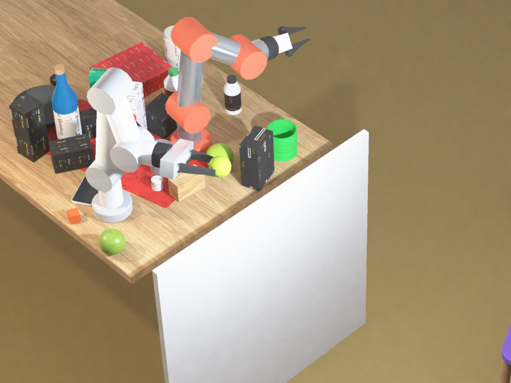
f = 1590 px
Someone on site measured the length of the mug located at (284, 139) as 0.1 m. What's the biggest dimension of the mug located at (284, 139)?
0.1 m
